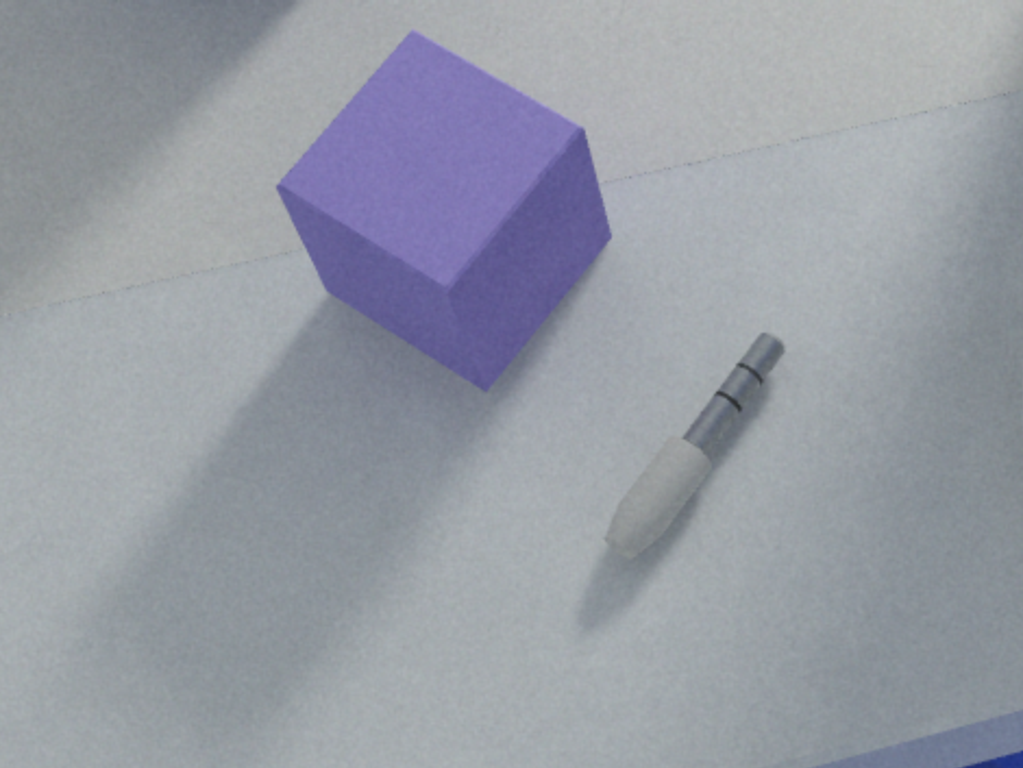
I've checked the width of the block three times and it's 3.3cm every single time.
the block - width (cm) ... 3.3
